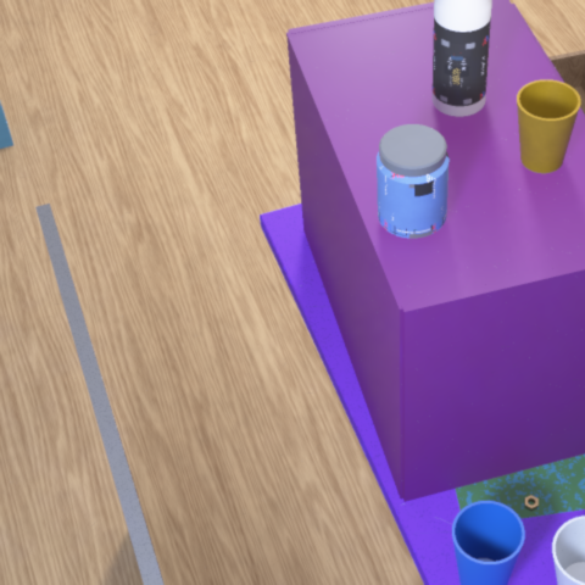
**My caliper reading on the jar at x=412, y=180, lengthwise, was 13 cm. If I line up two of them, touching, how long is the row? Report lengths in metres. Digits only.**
0.26

